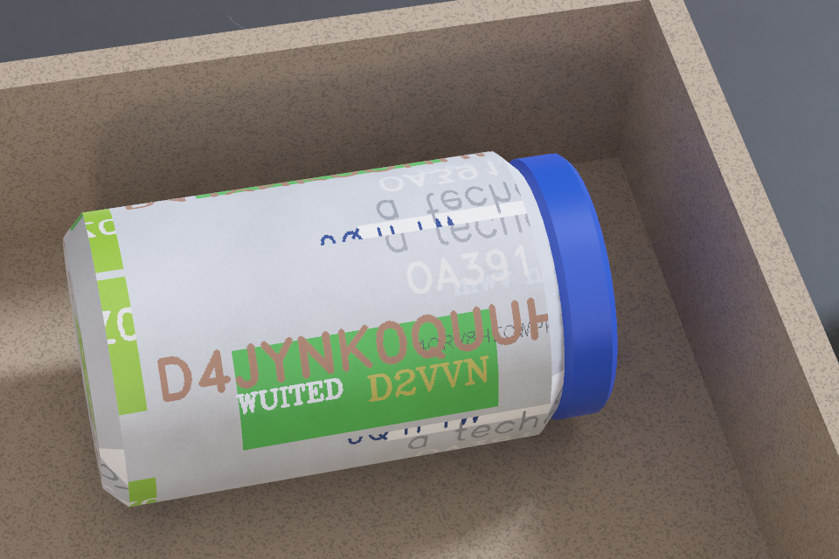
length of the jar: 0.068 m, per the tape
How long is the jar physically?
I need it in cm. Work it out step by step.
Actual size = 6.8 cm (your figure)
There's nothing to calculate: the length is 6.8 cm.
